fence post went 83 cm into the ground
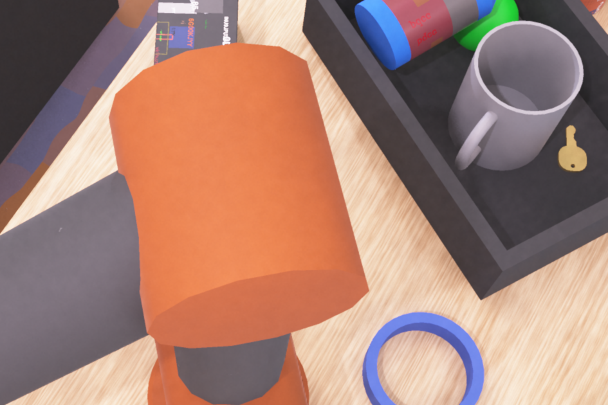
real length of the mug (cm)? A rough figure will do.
13 cm

